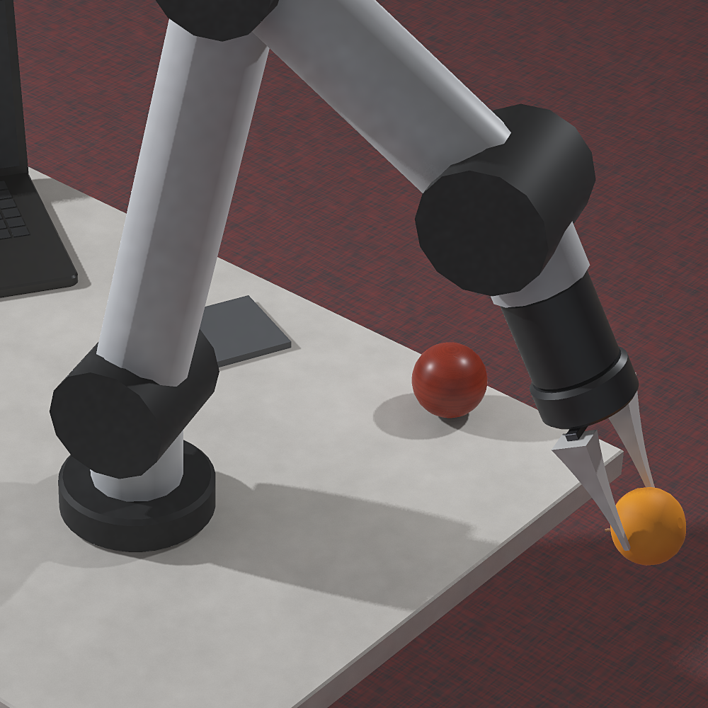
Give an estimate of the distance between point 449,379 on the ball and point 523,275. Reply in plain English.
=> The straight-line distance between point 449,379 on the ball and point 523,275 is 43 centimeters.
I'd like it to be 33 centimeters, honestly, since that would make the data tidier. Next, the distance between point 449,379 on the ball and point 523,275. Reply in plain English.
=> The distance from point 449,379 on the ball to point 523,275 is 43 centimeters.
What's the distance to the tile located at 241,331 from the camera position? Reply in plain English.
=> The scene depth at the tile located at 241,331 is 237 centimeters.
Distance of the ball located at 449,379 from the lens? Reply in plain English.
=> Measured from the camera, the ball located at 449,379 is 223 centimeters away.
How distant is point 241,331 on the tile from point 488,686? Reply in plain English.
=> A straight line from point 241,331 on the tile to point 488,686 would be 100 centimeters long.
